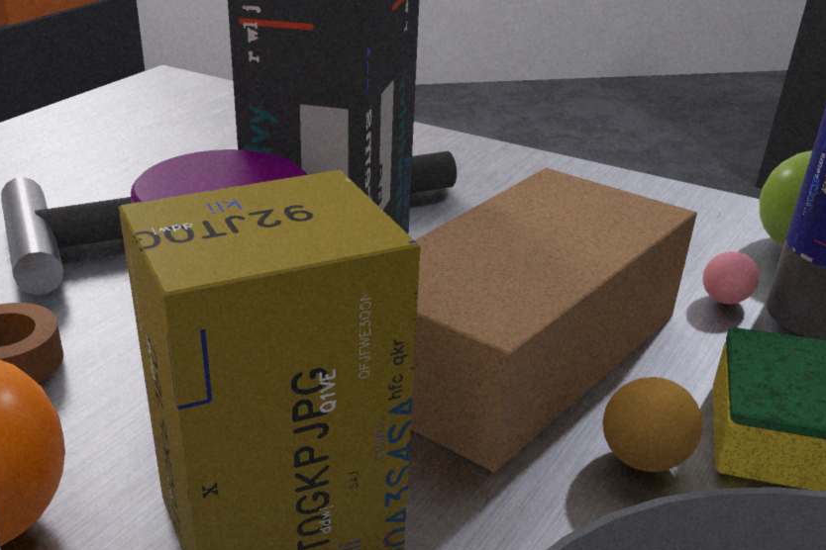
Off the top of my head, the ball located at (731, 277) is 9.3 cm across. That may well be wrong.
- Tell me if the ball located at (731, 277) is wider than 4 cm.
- no
